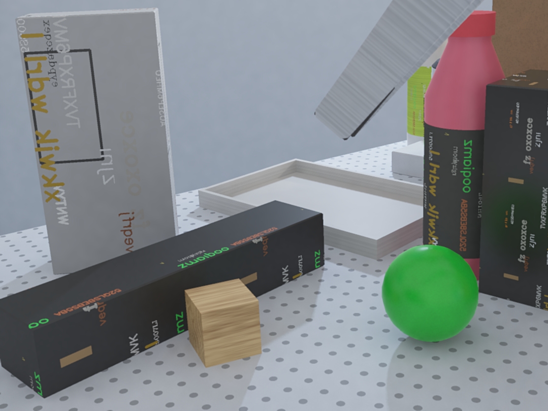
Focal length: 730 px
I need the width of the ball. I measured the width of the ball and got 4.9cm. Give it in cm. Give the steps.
Physical span = 4.9 cm (from the question)
Answer: 4.9 cm
